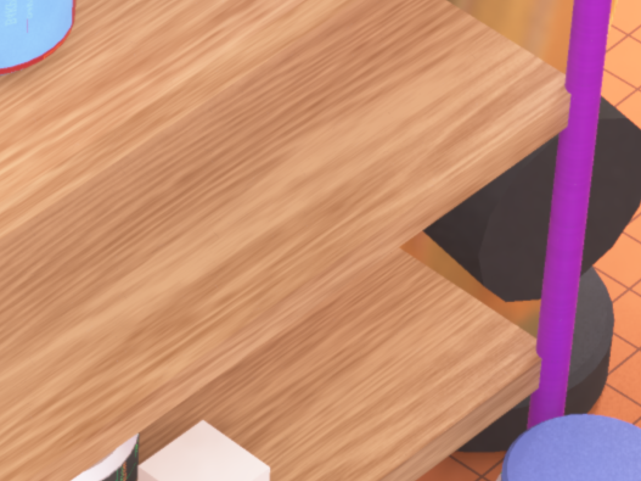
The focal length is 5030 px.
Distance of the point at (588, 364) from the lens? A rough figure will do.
8 feet

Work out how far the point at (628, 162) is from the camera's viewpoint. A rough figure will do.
7 feet

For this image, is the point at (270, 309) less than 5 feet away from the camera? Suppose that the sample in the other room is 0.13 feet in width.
nope

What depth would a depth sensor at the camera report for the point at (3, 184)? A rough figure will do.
6 feet

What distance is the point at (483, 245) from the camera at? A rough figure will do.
7 feet

